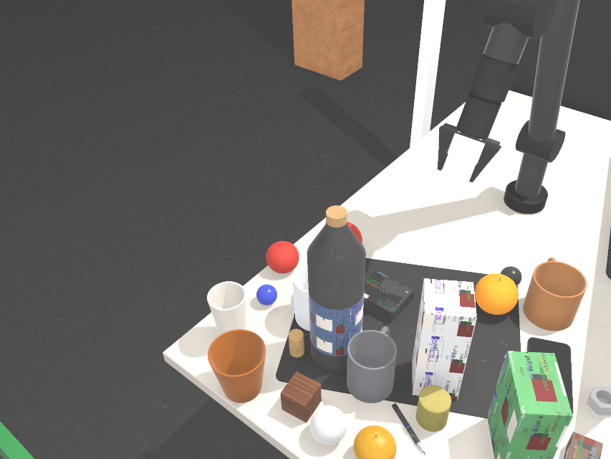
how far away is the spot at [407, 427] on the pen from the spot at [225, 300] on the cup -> Approx. 0.372 m.
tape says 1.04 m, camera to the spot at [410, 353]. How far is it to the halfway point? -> 0.52 m.
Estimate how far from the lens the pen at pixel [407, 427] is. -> Approx. 0.928 m.
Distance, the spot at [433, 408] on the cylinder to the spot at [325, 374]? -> Approx. 0.197 m.
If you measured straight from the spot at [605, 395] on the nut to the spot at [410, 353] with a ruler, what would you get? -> Approx. 0.309 m.
